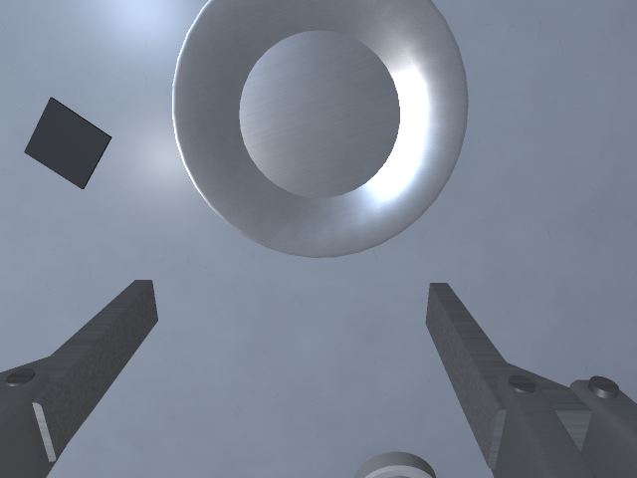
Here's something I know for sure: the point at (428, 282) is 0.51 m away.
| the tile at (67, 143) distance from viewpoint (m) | 0.46 |
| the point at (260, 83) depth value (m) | 0.43 |
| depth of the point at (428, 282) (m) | 0.51 |
